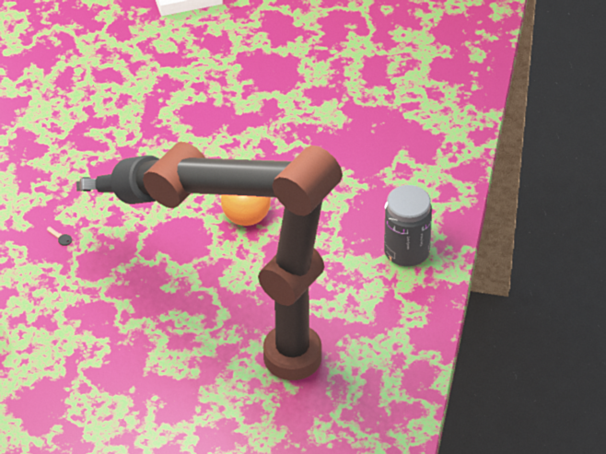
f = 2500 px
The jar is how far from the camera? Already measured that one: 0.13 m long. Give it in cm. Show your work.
Real span = 13.0 cm (given)
Edges: (407, 185), (407, 265)
Span in the image = 265 - 185 = 80 px
Depth = focal length · real span / span in the image = 2500 · 13.0 / 80 = 406.2 cm
